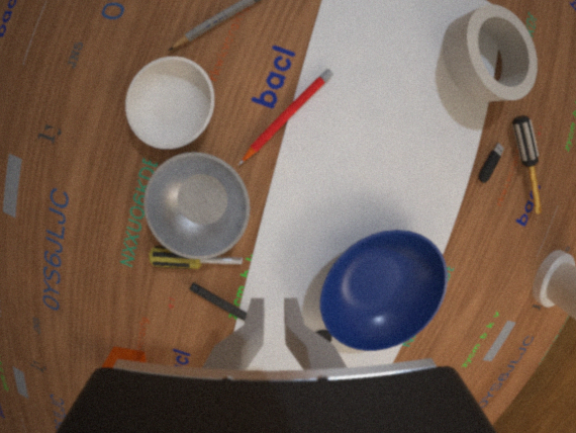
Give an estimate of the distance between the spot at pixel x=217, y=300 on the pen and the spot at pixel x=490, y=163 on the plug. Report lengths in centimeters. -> Approx. 34cm
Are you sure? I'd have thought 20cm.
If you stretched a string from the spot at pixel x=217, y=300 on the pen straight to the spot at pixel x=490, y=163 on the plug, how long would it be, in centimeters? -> Approx. 34cm
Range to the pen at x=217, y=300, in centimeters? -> Approx. 33cm
